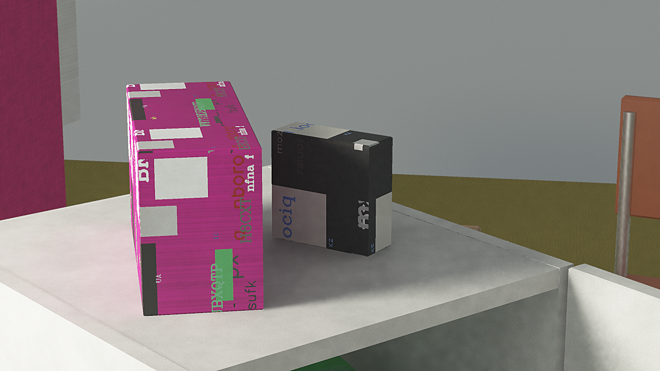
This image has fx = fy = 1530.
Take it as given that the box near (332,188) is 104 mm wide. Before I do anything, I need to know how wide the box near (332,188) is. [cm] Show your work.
True size = 10.4 cm (as stated)
So the width is 10.4 cm.
